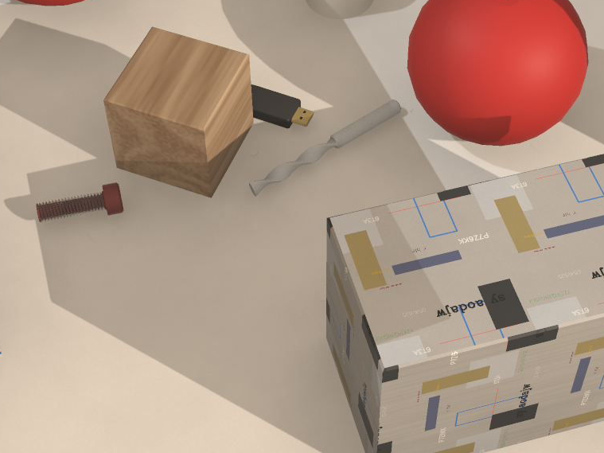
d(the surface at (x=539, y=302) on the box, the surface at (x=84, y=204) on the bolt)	19.6 cm
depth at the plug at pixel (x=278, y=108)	54.9 cm
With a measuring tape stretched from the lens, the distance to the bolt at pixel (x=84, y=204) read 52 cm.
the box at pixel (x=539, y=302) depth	41 cm
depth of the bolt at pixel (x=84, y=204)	52 cm
